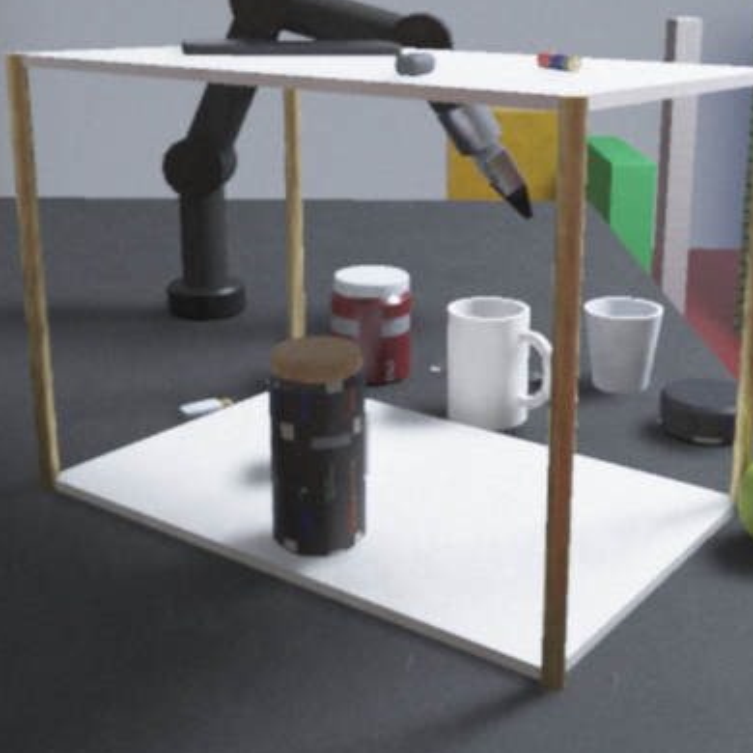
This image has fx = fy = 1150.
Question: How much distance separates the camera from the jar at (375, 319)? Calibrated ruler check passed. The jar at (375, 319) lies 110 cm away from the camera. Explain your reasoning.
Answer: Distance from the camera ≈ 110.0 cm (as stated)
Answer: 110.0 cm
